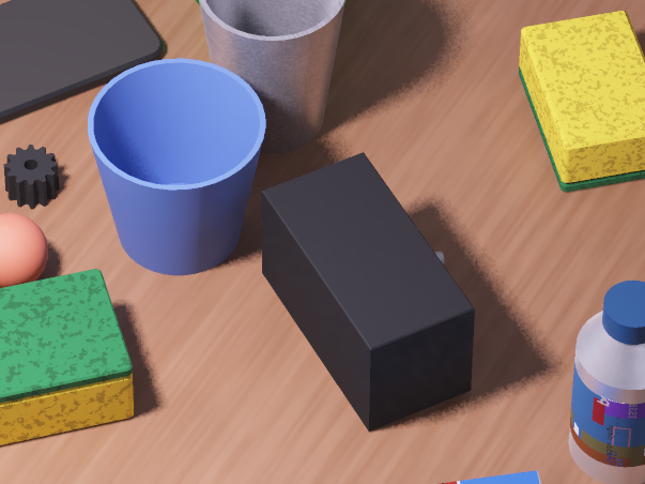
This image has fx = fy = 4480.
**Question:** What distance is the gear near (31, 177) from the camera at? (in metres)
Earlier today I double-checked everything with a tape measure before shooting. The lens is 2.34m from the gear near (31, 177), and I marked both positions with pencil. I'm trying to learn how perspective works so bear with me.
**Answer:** 2.34

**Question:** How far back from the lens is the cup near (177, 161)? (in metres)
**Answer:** 2.35

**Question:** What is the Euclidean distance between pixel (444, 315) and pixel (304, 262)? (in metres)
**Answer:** 0.08

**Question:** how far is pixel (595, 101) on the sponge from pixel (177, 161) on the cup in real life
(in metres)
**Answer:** 0.22

